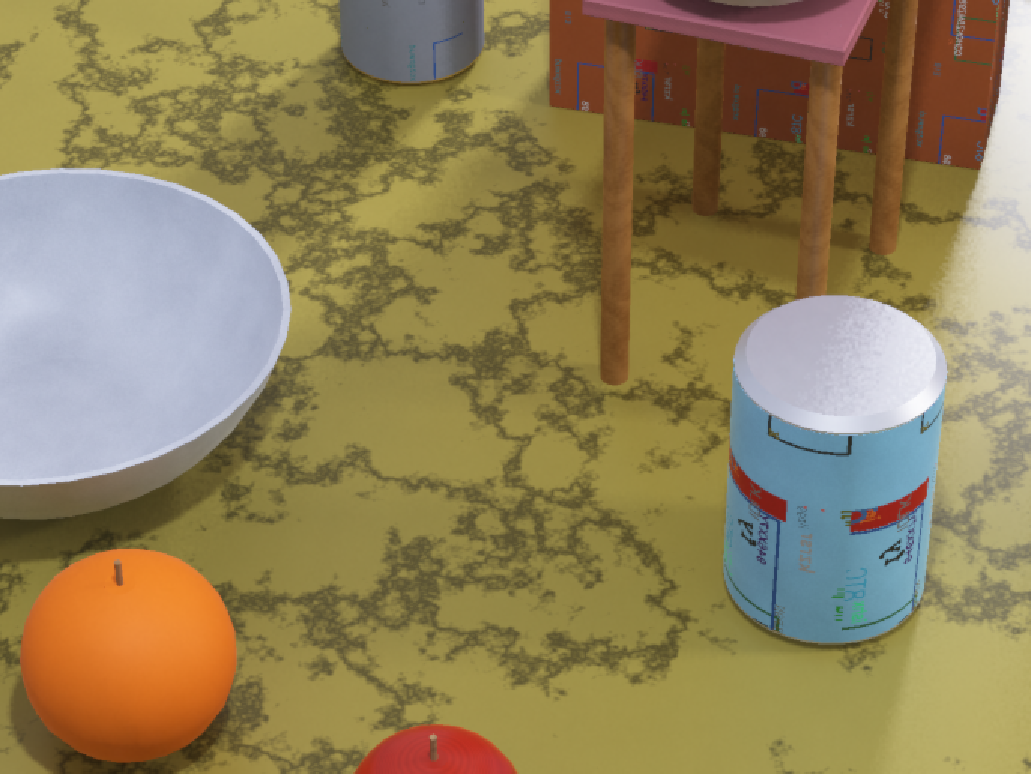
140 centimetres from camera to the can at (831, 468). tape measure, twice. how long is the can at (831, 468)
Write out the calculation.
Distance ≈ 140.0 cm (your figure)
Edge pixels: (821, 644), (844, 296)
Span in pixels = √((844 − 821)² + (644 − 296)²) = 349 px
Focal length ≈ 3080 px
True span = distance × span in pixels ÷ focal length = 140.0 × 349 ÷ 3080 = 15.9 cm
